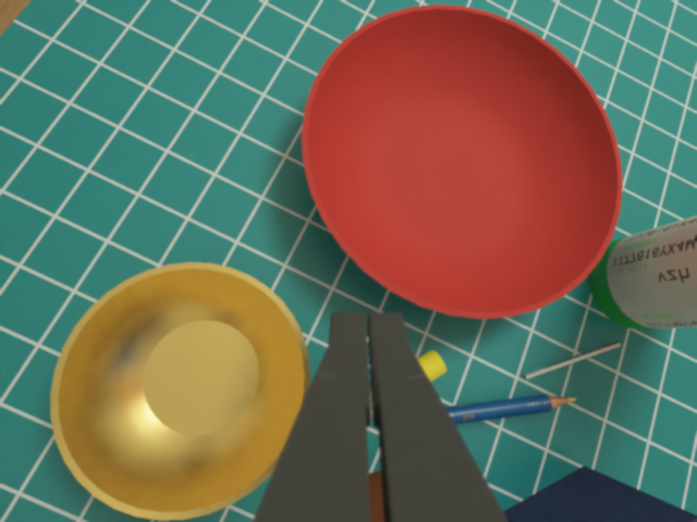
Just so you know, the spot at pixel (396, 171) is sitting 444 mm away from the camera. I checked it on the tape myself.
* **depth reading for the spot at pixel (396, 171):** 444 mm
